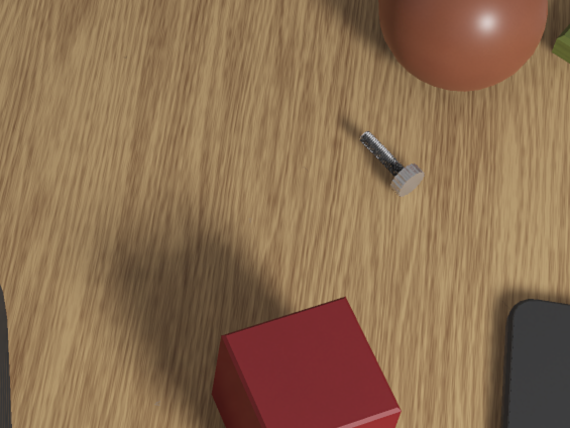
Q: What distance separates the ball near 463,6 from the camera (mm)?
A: 722
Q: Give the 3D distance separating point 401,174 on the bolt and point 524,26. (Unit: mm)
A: 79
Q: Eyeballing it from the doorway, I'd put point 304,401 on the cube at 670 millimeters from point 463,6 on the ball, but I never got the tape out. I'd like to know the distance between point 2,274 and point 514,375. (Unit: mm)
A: 206
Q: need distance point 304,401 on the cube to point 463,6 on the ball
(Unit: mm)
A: 187
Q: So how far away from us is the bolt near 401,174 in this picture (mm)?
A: 735
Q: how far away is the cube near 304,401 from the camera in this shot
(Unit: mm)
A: 633
